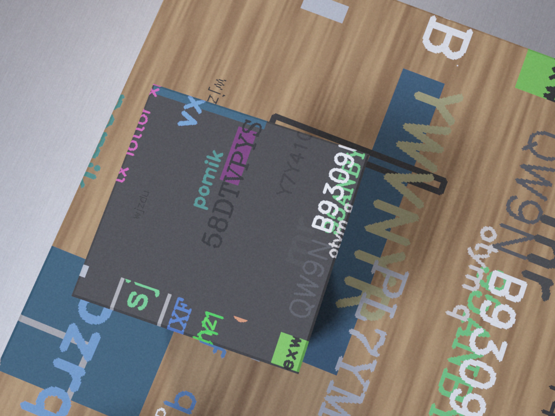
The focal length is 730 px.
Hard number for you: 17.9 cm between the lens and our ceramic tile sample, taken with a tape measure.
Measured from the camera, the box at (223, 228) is 22.1 cm away.
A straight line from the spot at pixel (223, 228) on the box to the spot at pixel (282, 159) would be 2.8 cm long.
